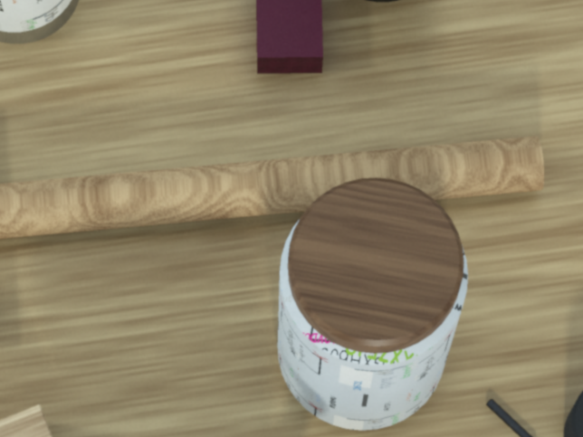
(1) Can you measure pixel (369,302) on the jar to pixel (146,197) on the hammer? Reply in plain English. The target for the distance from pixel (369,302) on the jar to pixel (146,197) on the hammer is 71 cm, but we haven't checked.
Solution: Roughly 17.2 cm in a straight line.
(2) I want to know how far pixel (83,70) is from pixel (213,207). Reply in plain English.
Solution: I'd say 9.8 cm.
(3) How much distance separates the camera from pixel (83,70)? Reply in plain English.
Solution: Maybe 110.9 cm.
